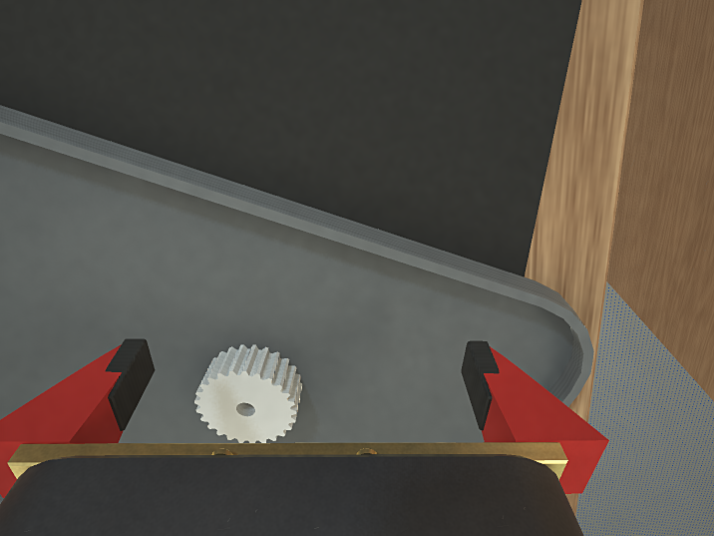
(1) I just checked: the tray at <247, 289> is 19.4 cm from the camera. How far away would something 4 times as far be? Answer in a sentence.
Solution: Going by the figure you gave, it's 77.6 cm.
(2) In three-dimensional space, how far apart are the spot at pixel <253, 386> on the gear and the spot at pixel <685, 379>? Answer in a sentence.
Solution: From the spot at pixel <253, 386> on the gear to the spot at pixel <685, 379> it is 130 cm.
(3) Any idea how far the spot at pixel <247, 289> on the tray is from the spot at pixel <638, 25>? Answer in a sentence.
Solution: The distance from the spot at pixel <247, 289> on the tray to the spot at pixel <638, 25> is 17.4 cm.
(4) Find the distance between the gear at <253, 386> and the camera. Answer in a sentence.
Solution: The gear at <253, 386> sits 19.7 cm from the camera.
